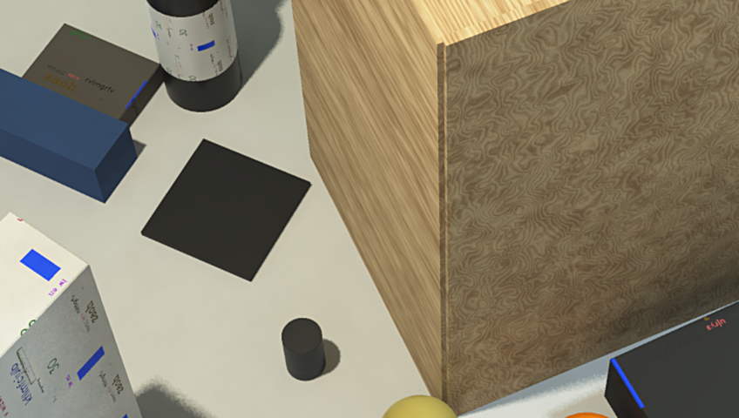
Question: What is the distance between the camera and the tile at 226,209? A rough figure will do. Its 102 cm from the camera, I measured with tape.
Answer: 102 cm.

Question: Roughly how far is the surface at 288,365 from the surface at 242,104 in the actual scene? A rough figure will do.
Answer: 19 cm.

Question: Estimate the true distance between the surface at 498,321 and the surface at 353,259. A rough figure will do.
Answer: 15 cm.

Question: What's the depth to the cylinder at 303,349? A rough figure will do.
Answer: 94 cm.

